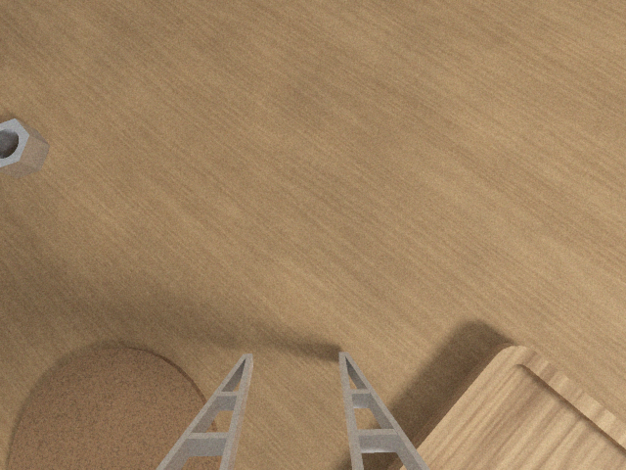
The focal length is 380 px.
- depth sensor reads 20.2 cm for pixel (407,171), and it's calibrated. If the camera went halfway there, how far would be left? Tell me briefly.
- That would be 10.1 cm.
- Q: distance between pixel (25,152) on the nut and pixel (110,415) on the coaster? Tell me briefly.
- Straight line: 16.1 cm.
